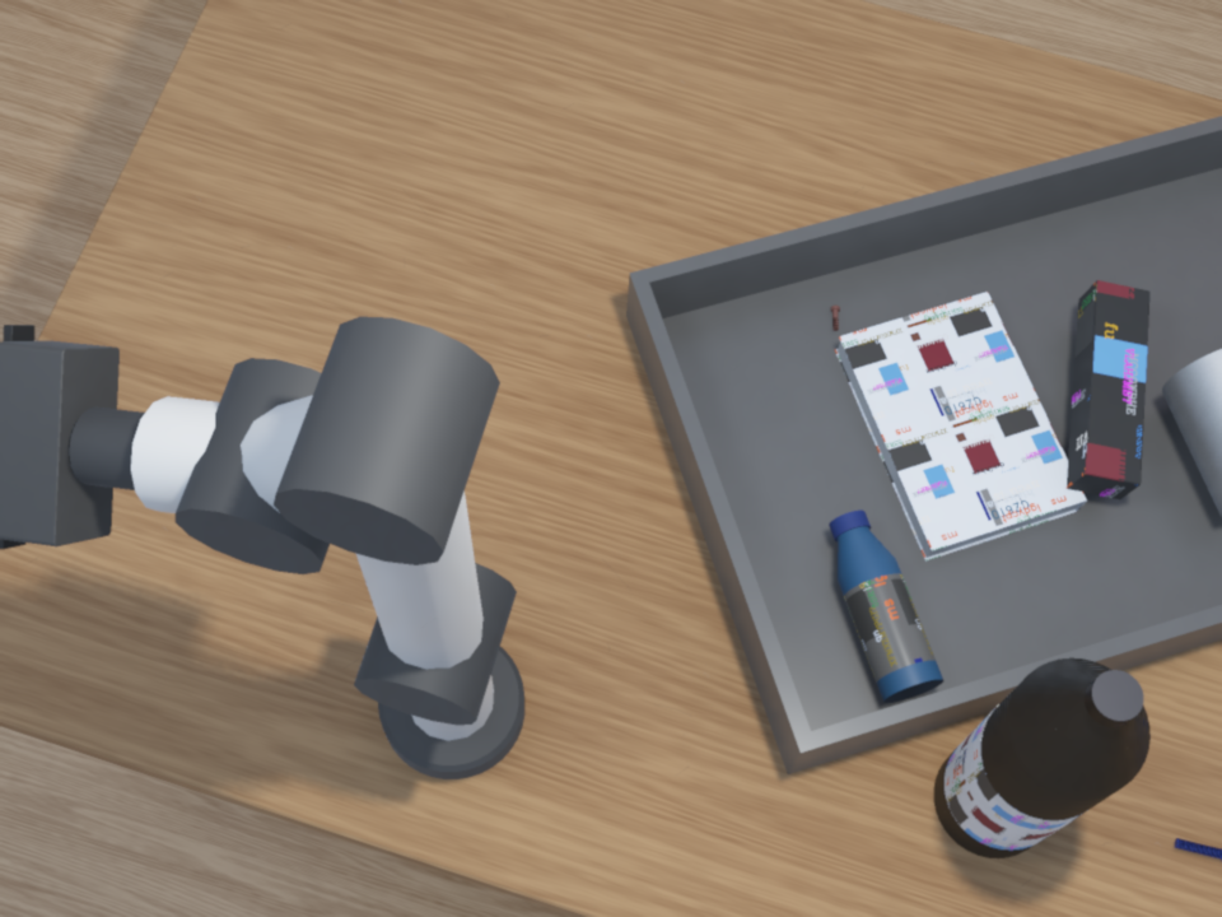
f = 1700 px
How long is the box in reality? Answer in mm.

173 millimeters.

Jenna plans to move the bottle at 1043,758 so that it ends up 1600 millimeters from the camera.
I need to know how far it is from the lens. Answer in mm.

1031 millimeters.

